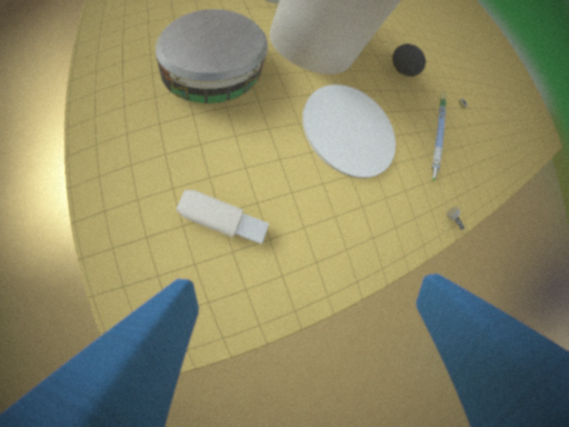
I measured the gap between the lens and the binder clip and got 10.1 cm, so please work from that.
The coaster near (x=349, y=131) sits 19.7 cm from the camera.
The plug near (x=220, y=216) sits 15 cm from the camera.
